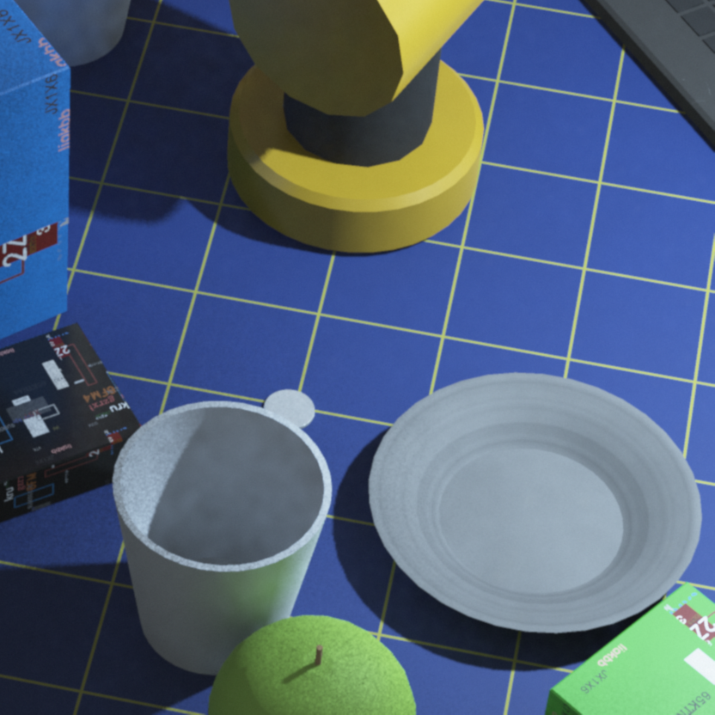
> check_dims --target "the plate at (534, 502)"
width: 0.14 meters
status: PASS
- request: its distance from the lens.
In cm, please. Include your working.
Actual span = 14.0 cm (as stated)
Endpoints: (370, 472), (699, 532)
Apparent span = √((699 − 370)² + (532 − 472)²) = 334 px
Focal length ≈ 3230 px
Distance from the camera = focal length × actual span ÷ apparent span = 3230 × 14.0 ÷ 334 = 135.4 cm
